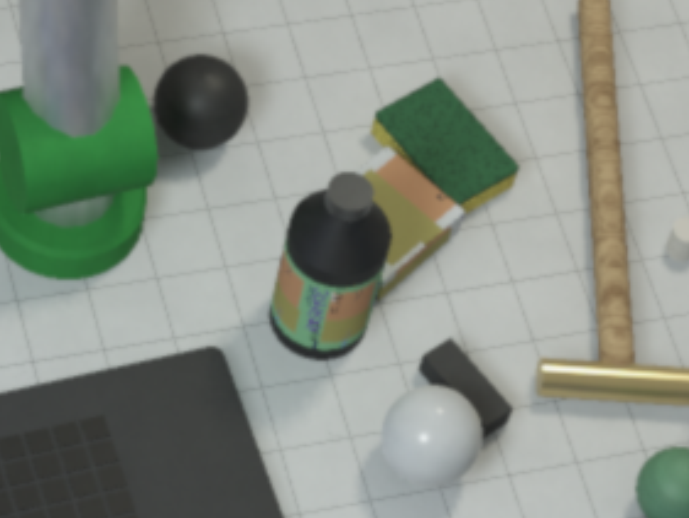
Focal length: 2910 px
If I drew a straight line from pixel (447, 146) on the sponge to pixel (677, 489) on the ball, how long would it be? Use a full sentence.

A string stretched from pixel (447, 146) on the sponge to pixel (677, 489) on the ball would measure 0.31 meters.

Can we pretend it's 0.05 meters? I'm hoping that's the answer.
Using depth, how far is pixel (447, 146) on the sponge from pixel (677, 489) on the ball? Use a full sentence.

The straight-line distance between pixel (447, 146) on the sponge and pixel (677, 489) on the ball is 0.31 meters.

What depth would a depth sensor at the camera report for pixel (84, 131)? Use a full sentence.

The depth of pixel (84, 131) is 1.89 meters.

